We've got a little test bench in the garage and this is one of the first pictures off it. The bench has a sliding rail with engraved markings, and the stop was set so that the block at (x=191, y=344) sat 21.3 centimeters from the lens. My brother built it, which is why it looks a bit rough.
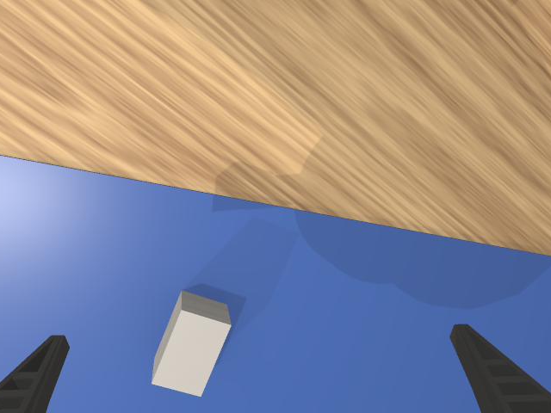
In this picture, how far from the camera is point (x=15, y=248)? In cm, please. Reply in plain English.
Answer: 21 centimeters.
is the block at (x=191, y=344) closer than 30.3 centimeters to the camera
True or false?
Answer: true
